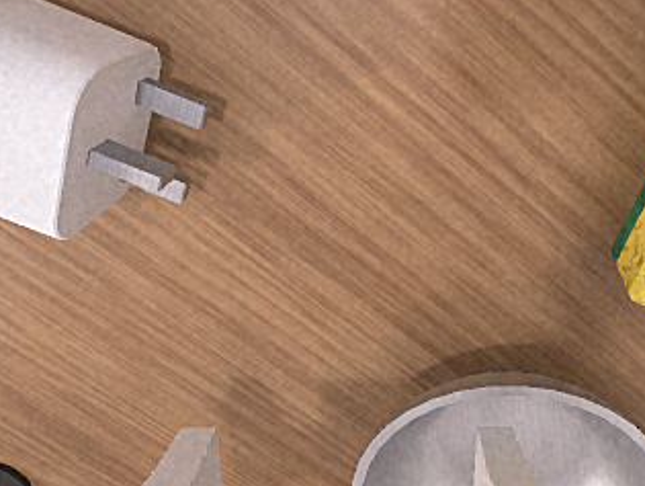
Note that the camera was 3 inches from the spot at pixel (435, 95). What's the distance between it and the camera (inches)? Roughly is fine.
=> 3
